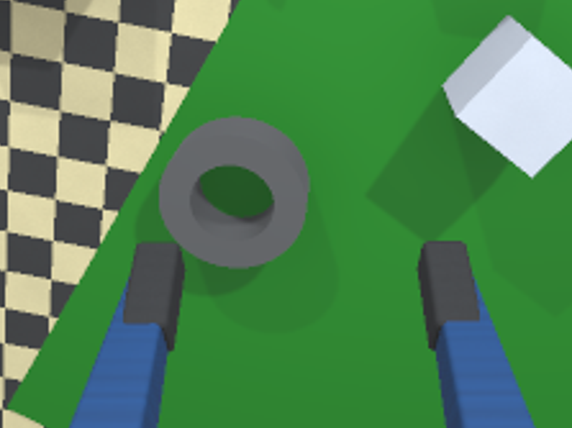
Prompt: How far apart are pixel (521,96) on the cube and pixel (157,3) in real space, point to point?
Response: Roughly 13.2 cm

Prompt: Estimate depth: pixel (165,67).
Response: Roughly 24.9 cm

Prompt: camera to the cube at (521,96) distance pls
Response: Roughly 20.7 cm

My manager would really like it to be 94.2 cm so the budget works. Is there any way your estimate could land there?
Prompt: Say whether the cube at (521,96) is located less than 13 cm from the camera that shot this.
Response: No

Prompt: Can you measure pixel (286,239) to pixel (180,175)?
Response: Roughly 4.7 cm

